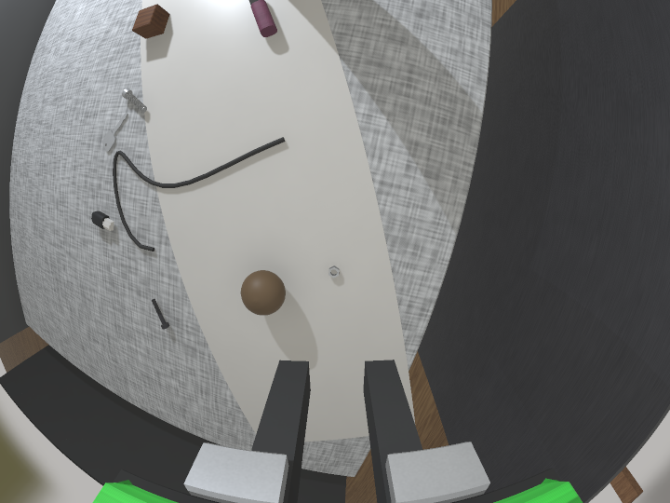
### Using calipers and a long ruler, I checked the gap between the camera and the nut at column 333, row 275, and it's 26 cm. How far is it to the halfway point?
13 cm

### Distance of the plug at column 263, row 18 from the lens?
approximately 19.2 cm

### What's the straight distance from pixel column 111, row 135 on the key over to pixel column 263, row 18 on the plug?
approximately 23.1 cm

